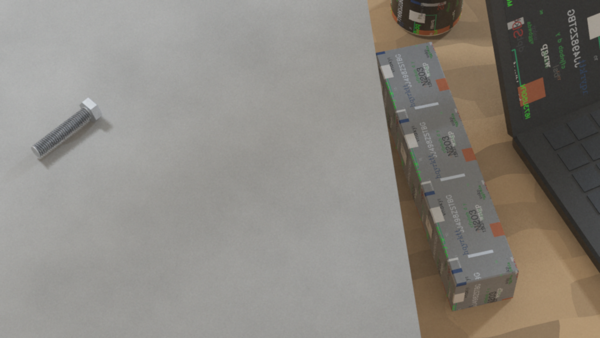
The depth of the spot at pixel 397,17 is 1091 millimeters.
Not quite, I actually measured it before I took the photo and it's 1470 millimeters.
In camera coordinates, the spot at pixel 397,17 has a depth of 1470 millimeters.
